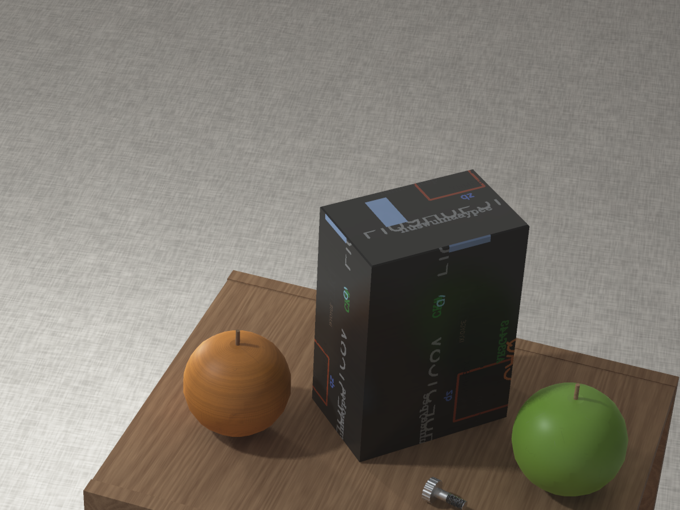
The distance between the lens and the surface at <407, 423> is 1100 millimetres.
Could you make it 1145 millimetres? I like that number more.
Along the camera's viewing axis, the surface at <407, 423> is 1100 millimetres out.
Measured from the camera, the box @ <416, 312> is 1052 millimetres away.
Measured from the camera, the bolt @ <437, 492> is 1068 millimetres away.
